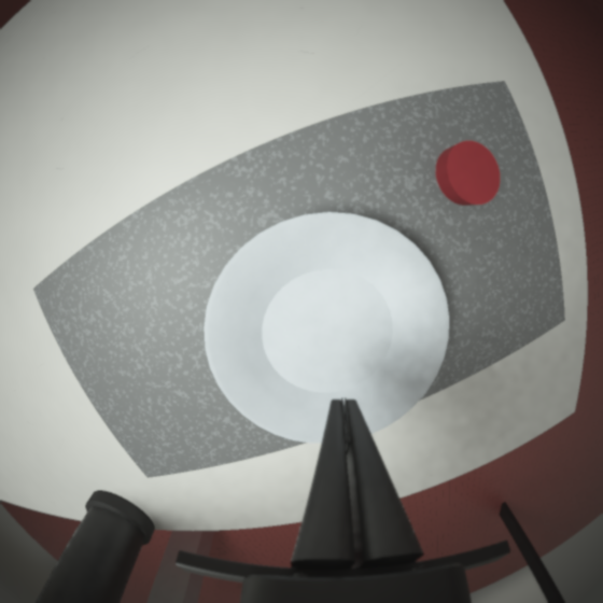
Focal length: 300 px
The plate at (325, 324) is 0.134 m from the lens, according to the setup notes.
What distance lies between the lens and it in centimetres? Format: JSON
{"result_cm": 13.4}
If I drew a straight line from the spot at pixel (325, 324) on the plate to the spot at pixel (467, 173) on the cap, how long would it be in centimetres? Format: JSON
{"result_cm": 9.4}
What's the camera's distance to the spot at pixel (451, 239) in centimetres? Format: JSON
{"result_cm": 12.7}
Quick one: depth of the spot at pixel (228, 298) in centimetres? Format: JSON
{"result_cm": 12.2}
